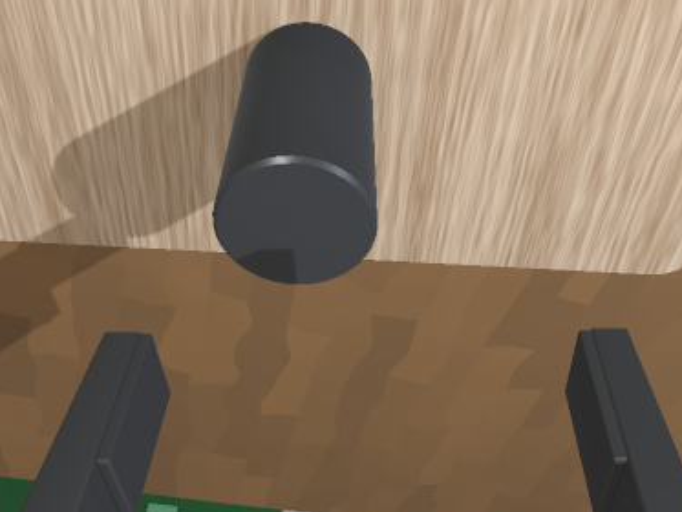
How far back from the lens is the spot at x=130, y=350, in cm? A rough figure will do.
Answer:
13
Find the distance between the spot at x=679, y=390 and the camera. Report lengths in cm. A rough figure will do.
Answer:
38
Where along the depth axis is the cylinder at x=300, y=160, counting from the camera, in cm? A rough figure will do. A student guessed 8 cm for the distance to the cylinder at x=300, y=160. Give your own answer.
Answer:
19
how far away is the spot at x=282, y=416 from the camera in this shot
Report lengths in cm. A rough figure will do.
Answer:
39
